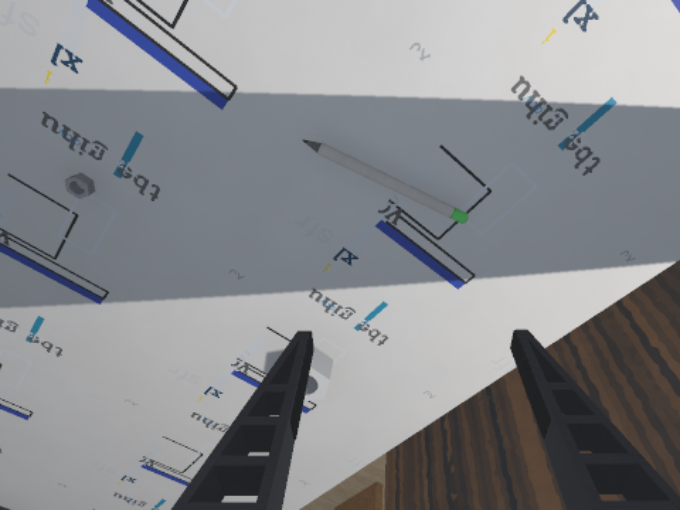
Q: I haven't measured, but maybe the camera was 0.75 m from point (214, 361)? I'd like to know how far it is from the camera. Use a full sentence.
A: The range from the camera to point (214, 361) is 0.352 m.
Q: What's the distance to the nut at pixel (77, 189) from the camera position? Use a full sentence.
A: The depth of the nut at pixel (77, 189) is 0.275 m.
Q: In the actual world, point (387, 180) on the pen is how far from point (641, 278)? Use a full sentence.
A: In the real scene, point (387, 180) on the pen and point (641, 278) are separated by 0.184 m, point to point.
